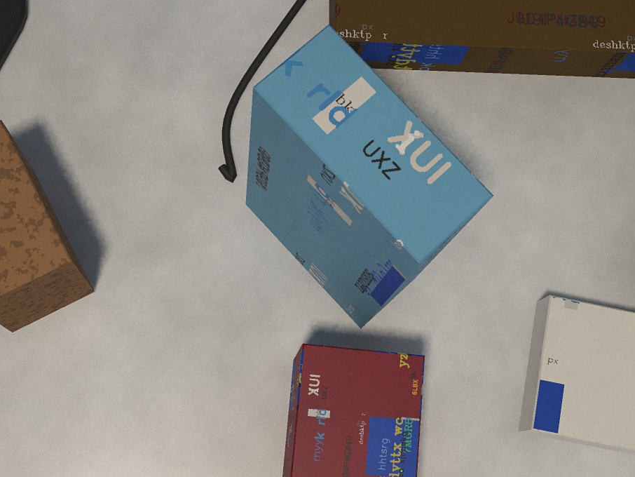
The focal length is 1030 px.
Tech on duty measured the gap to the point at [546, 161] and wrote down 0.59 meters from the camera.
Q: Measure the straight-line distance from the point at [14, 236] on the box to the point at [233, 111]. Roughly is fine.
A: roughly 0.16 meters
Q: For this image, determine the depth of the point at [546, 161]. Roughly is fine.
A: 0.59 meters
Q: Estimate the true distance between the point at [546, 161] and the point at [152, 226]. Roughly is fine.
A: roughly 0.23 meters
